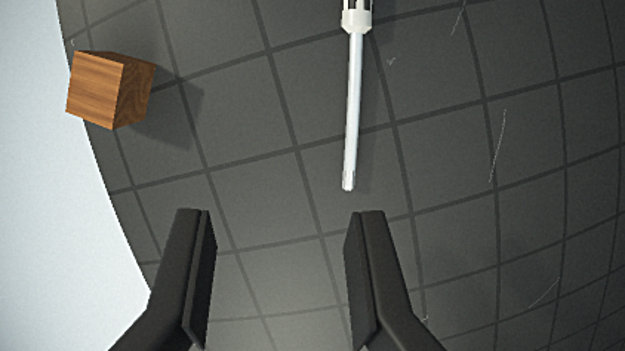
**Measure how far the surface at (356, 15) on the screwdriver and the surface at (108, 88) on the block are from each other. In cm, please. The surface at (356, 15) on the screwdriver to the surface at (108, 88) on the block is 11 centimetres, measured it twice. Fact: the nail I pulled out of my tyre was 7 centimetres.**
11 centimetres.

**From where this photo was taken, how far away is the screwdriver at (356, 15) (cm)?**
13 centimetres.

